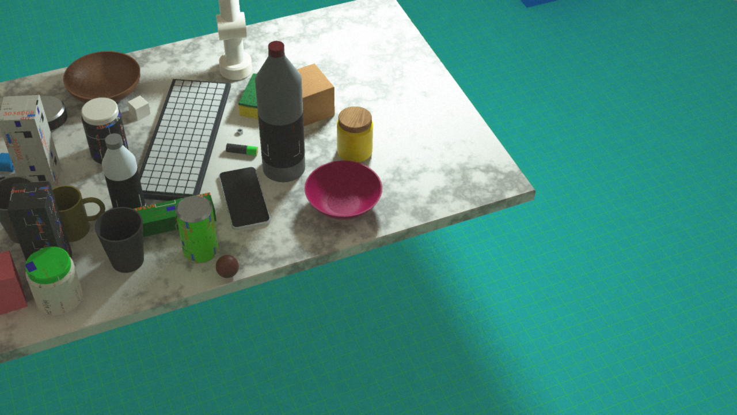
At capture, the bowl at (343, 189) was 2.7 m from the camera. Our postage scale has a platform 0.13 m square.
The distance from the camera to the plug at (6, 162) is 2.71 m.
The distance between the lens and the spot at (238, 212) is 2.63 m.
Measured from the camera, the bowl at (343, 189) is 2.7 m away.
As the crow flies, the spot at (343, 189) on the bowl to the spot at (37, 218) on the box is 0.82 m.
